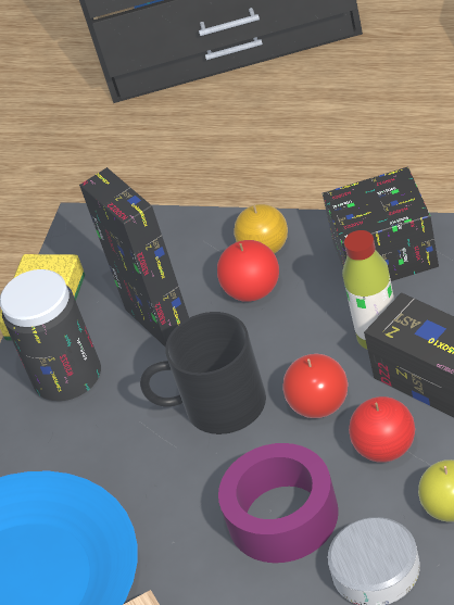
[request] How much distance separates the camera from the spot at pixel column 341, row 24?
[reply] 3.64m
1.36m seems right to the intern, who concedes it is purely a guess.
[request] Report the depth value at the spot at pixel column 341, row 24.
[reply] 3.64m
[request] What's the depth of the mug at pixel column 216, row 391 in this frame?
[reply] 1.75m
